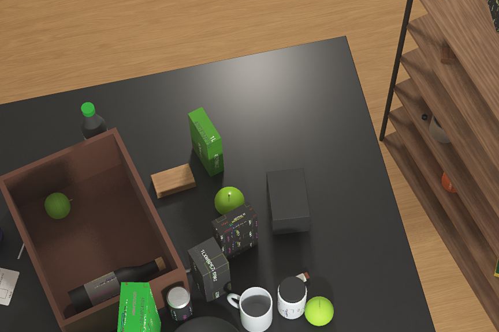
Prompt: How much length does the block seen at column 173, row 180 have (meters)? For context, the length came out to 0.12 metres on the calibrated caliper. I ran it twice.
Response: 0.12 metres

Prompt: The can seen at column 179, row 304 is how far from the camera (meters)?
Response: 3.01 metres

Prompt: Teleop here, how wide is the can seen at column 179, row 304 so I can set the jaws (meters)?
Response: 0.06 metres

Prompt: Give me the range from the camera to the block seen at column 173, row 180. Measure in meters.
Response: 3.3 metres

